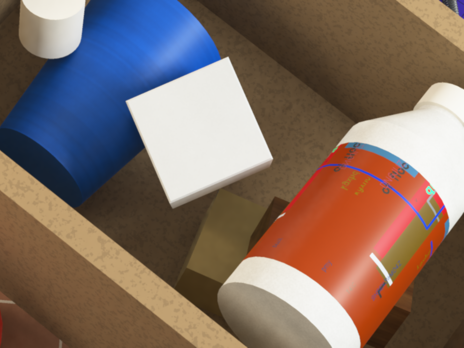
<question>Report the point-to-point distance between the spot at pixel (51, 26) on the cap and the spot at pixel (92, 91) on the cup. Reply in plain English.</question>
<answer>I get 1.4 inches.</answer>
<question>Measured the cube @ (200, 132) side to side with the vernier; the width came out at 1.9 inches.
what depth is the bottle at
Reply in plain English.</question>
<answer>27 inches from the camera.</answer>
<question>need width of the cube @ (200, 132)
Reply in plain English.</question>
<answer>1.9 inches wide.</answer>
